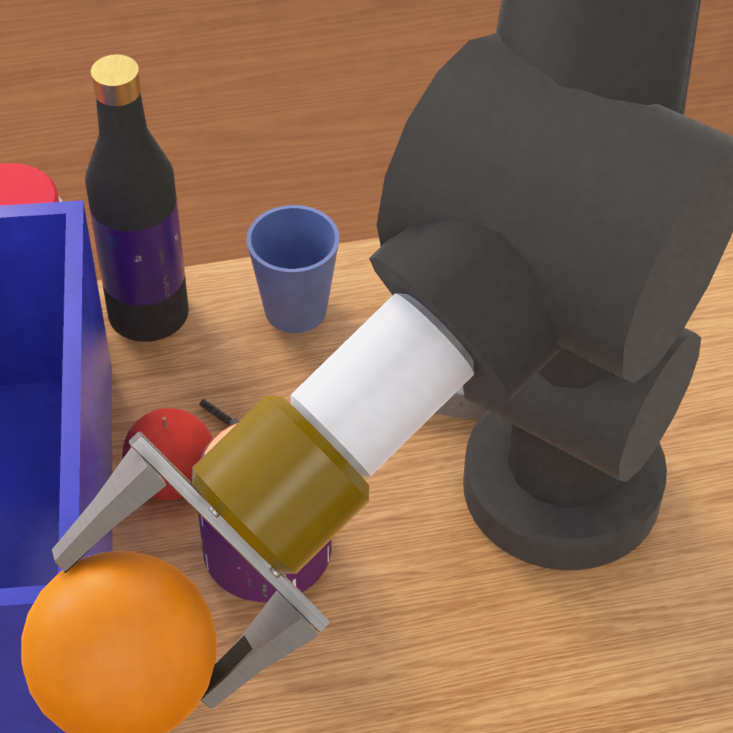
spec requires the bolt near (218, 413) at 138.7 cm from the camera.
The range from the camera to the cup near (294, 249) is 123.5 cm.
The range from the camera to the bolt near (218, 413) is 117.9 cm.
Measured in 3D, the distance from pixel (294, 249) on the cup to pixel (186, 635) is 63.9 cm.
